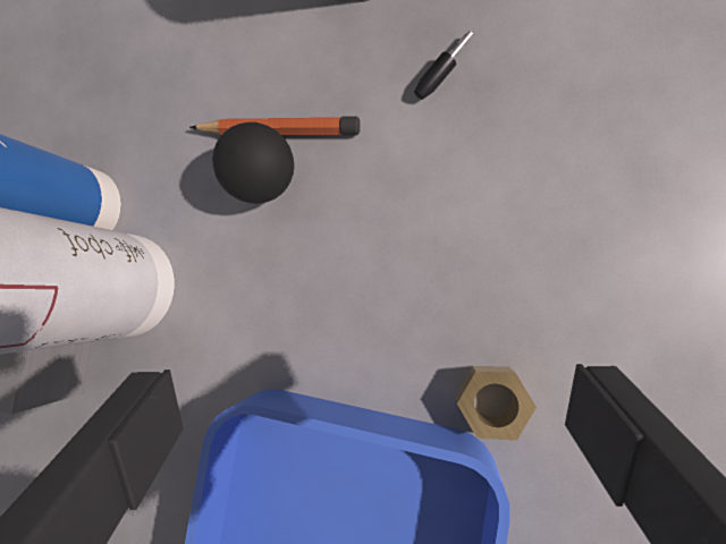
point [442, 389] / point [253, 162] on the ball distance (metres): 0.153
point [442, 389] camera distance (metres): 0.221
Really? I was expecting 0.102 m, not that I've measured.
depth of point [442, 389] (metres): 0.221
